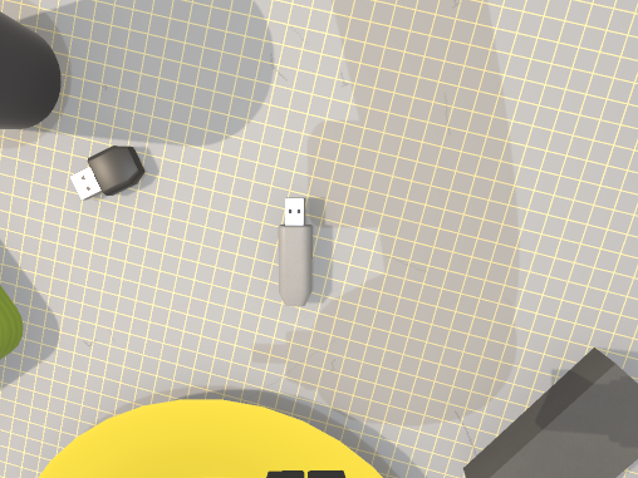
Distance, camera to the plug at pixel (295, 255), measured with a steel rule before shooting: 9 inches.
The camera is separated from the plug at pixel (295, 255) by 9 inches.
